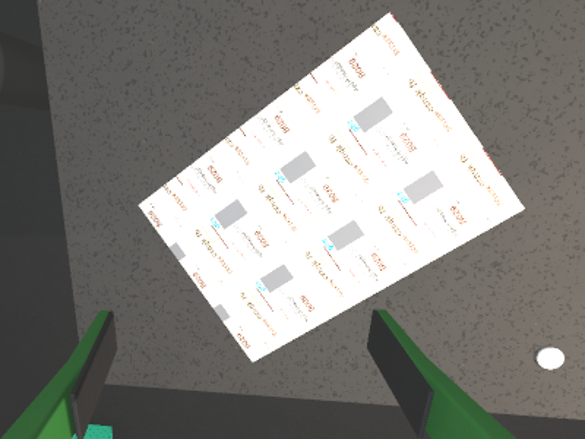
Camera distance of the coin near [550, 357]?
396 mm
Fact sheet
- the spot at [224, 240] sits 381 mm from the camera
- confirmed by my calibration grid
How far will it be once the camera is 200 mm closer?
181 mm
